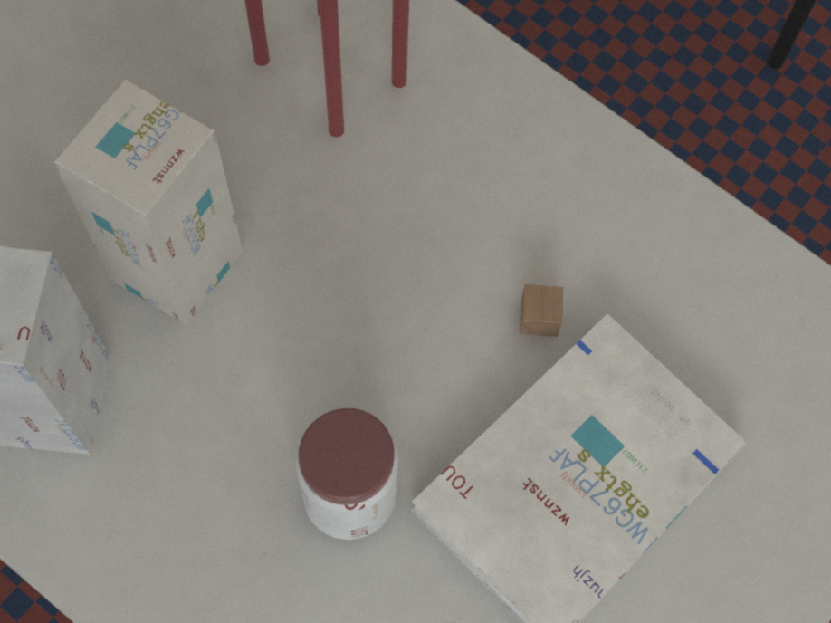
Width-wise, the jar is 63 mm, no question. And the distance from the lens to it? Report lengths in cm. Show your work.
Actual size = 6.3 cm (from the question)
Edge pixels: (297, 474), (396, 474)
Size in the image = 396 − 297 = 99 px
Focal length ≈ 1300 px
Depth = focal length × actual size / size in the image = 1300 × 6.3 / 99 = 82.7 cm
